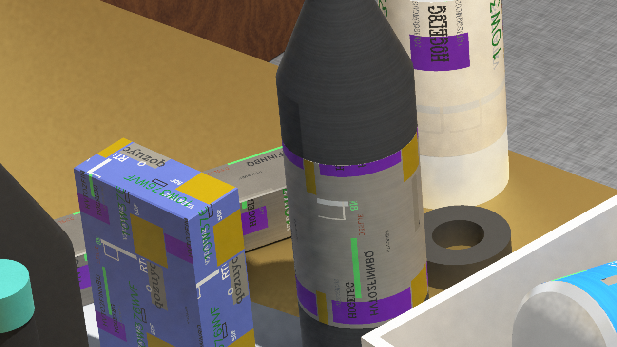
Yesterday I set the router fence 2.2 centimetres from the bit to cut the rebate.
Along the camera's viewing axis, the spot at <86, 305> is 158.4 centimetres out.
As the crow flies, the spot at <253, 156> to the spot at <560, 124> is 136 centimetres.
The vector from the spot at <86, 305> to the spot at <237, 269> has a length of 19.5 centimetres.
